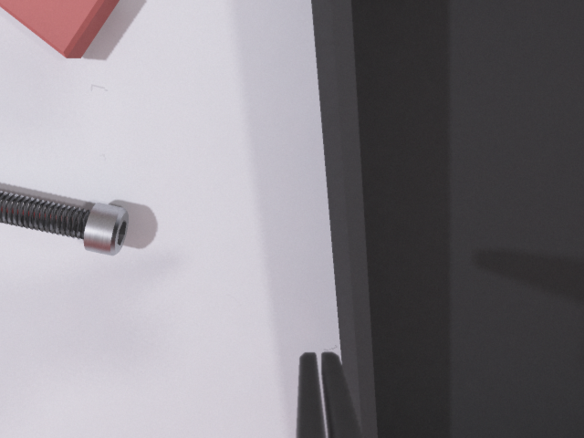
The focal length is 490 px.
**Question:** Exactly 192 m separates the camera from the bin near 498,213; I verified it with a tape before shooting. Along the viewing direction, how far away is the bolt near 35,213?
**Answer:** 174 millimeters.

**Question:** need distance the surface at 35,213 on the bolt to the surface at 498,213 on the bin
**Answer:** 175 millimeters.

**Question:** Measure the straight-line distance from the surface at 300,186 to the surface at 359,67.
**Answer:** 49 millimeters.

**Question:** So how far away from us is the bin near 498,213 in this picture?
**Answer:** I think there's been a mix-up: it looks like 192 millimeters, not 192 m.

